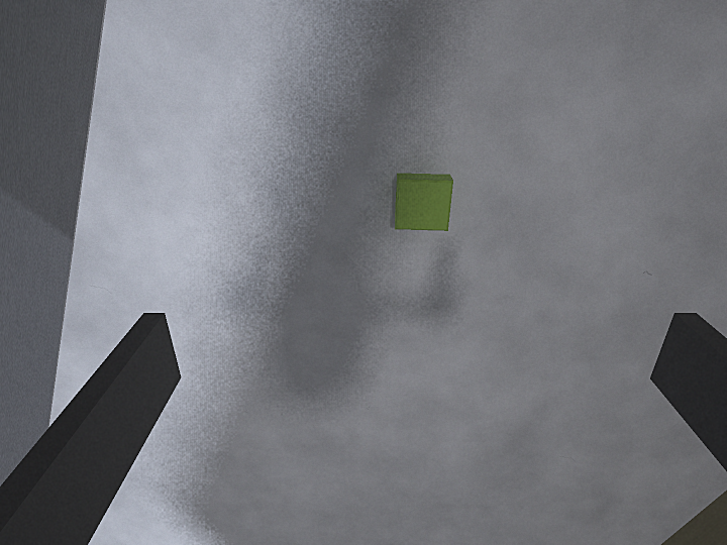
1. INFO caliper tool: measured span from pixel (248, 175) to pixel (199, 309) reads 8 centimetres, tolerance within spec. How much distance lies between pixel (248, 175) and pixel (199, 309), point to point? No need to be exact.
8 centimetres.
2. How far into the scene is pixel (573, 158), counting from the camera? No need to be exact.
19 centimetres.
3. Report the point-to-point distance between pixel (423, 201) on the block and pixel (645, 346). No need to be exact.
15 centimetres.
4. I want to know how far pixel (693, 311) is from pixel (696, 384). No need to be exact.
20 centimetres.
